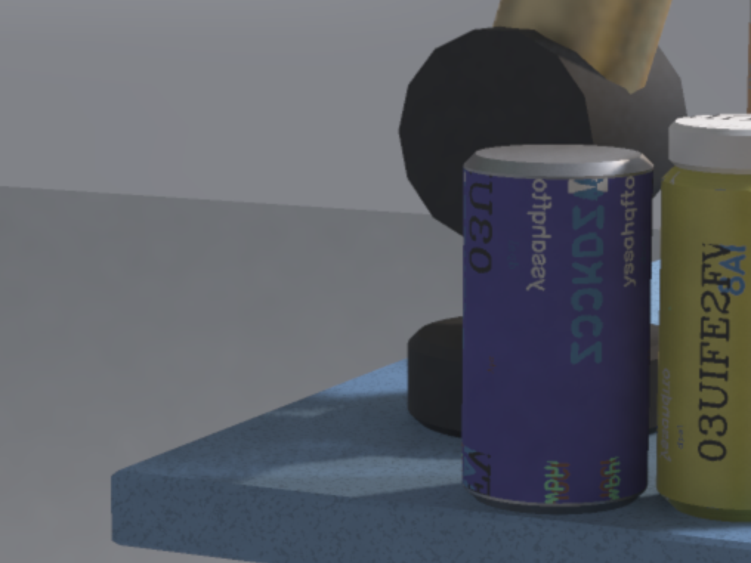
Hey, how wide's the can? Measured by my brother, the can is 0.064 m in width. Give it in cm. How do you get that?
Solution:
Physical size ~ 6.4 cm (as stated)
No estimate is needed, so the answer is 6.4 cm.
